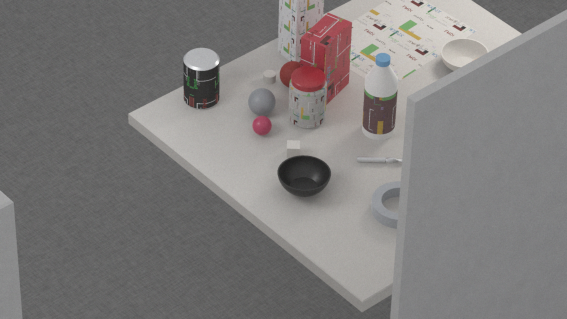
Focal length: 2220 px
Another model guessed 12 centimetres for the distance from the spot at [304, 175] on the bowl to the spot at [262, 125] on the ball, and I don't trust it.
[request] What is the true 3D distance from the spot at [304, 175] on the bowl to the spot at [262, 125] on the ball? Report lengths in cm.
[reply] 15 cm.
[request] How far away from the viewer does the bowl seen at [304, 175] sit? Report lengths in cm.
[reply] 441 cm.
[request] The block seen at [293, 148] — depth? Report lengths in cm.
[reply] 444 cm.
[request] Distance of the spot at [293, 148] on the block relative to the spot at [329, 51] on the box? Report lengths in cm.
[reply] 22 cm.
